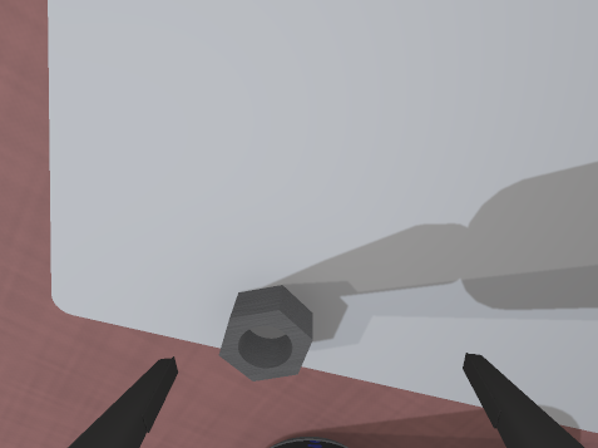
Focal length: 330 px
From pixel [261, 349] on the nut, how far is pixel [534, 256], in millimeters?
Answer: Somewhere around 117 millimeters.
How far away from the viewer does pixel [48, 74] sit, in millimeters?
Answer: Its depth is about 109 millimeters.
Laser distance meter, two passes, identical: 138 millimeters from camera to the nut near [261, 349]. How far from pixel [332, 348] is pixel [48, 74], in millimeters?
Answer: I get 143 millimeters.
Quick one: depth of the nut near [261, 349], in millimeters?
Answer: No need to estimate: it's 138 millimeters.
